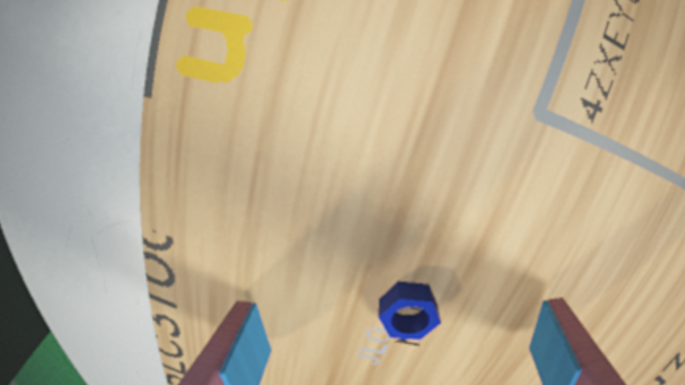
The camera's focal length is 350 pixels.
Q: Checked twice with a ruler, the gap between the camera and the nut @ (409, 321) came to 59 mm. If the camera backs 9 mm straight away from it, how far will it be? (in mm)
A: 68 mm.
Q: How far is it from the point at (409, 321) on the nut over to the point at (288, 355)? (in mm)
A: 28 mm.
